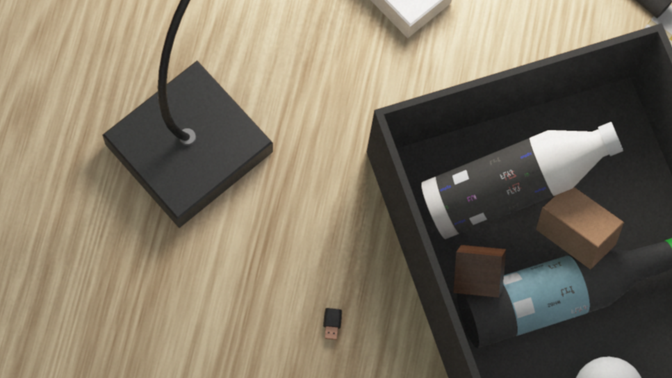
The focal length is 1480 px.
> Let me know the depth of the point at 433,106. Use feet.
4.8
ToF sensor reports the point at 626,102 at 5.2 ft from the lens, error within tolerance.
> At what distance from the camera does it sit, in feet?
5.2
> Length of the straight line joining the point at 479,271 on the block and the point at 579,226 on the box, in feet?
0.4
